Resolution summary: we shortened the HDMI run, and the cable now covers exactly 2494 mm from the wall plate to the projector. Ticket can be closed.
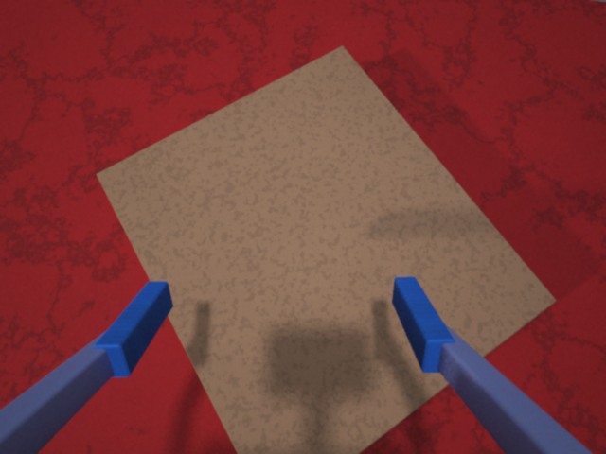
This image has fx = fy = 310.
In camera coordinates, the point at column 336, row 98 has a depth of 236 mm.
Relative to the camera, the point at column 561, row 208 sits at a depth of 252 mm.
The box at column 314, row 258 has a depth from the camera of 202 mm.
